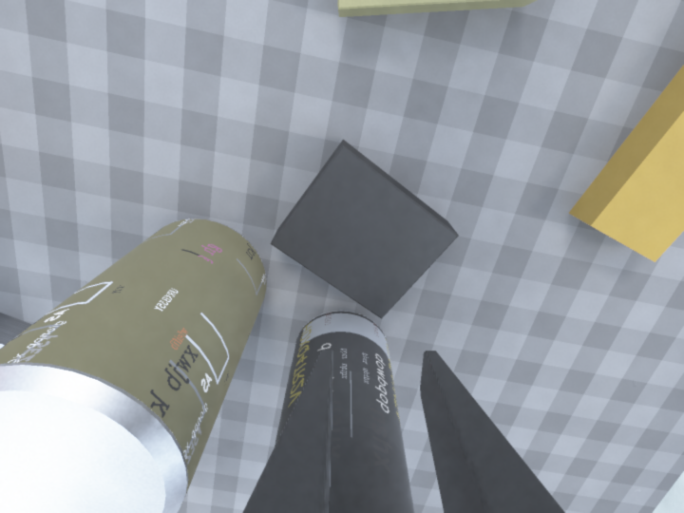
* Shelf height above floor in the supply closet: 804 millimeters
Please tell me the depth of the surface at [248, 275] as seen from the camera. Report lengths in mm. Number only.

182

